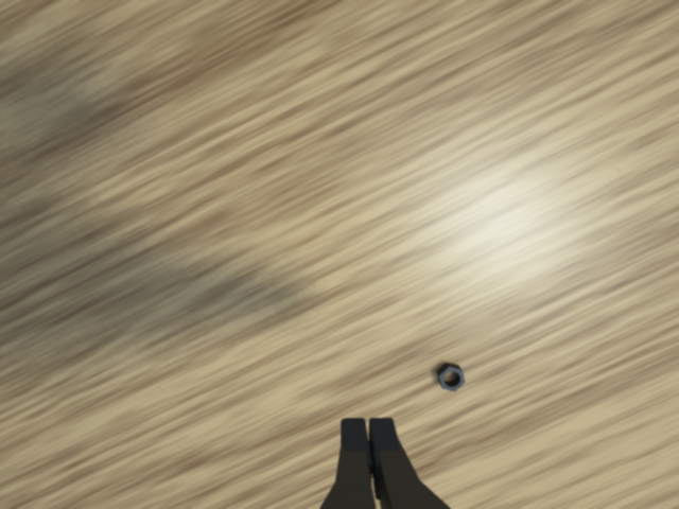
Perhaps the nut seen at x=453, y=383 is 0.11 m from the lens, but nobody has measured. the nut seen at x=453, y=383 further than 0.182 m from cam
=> Yes.
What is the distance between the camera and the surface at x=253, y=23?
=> 0.201 m.
